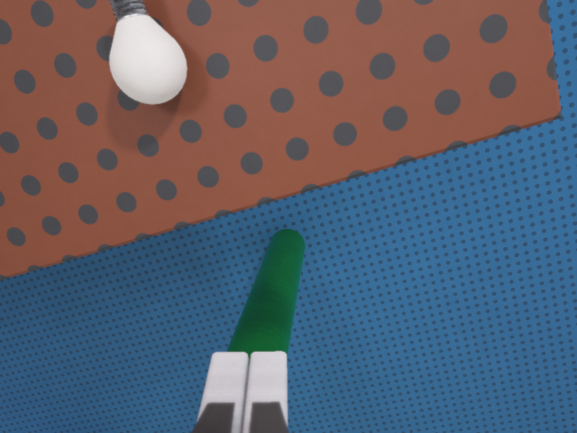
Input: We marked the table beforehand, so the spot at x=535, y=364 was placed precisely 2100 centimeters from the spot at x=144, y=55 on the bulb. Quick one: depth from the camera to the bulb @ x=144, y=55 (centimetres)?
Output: I'd say 15.4 centimeters.
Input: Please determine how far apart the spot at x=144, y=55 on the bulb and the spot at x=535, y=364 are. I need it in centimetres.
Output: I think there's been a mix-up: it looks like 121.8 centimeters, not 2100 centimeters.
